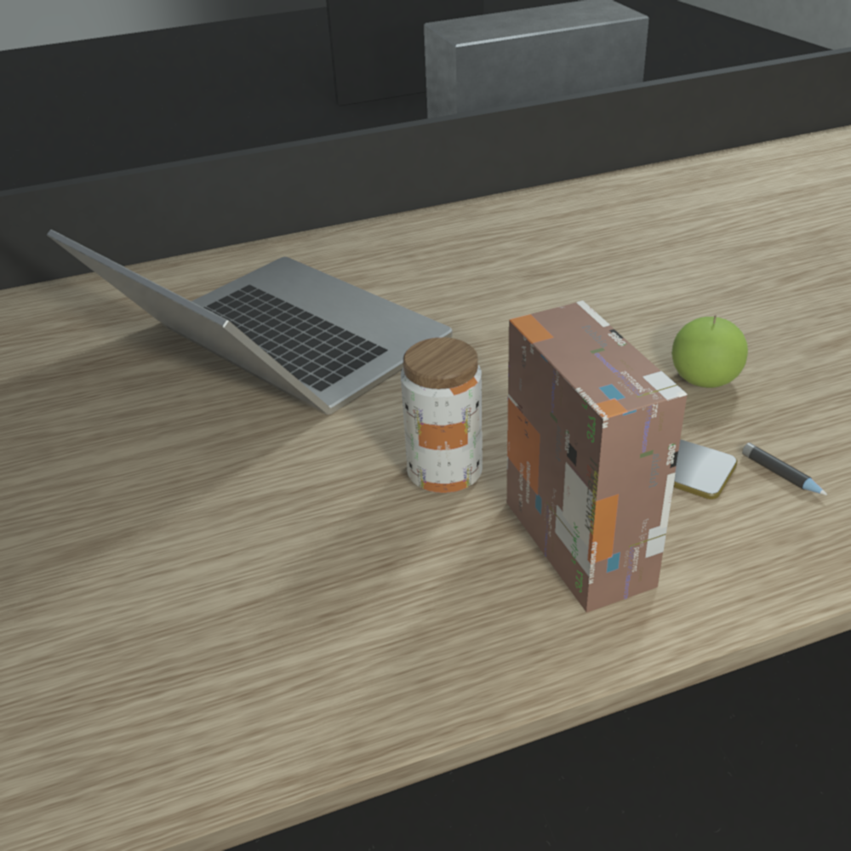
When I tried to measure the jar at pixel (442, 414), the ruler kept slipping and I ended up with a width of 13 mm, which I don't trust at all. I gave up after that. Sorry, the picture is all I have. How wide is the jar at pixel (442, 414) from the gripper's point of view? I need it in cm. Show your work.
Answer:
Distance ~ 91.8 cm
Endpoints: (404, 415), (481, 414)
Apparent size = sqrt((481 - 404)**2 + (415 - 414)**2) = 77 px
Focal length ~ 960 px
Actual size = distance * apparent size / focal length = 91.8 * 77 / 960 = 7.4 cm
